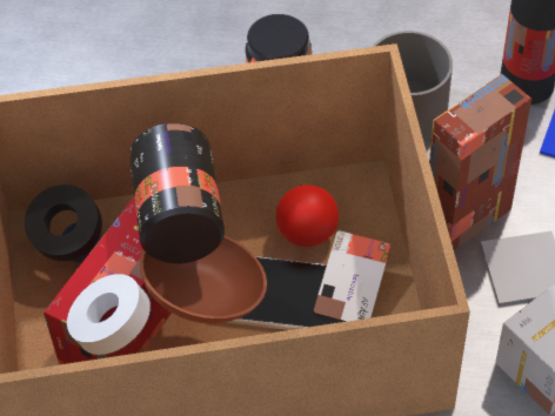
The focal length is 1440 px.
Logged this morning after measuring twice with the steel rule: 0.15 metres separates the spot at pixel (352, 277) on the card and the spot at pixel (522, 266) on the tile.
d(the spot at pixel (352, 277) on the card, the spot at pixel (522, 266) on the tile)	0.15 metres
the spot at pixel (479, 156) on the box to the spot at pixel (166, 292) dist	0.27 metres
